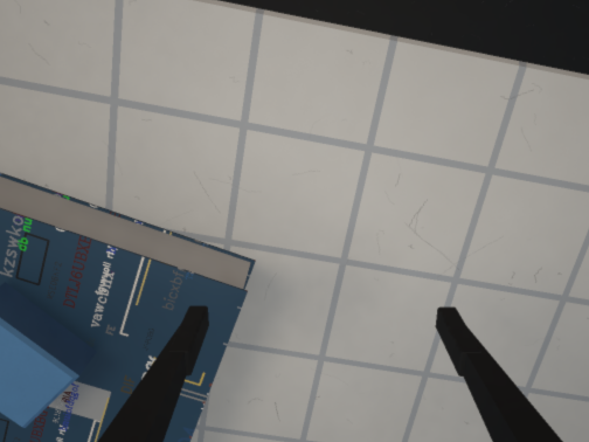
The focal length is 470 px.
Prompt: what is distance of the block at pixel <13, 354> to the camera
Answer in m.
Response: Approximately 0.19m.

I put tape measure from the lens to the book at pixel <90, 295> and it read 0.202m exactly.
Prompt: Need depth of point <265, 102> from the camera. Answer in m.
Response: Approximately 0.202m.

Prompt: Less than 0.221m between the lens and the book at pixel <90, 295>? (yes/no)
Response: Yes.

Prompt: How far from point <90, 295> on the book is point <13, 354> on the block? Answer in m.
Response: Approximately 0.035m.

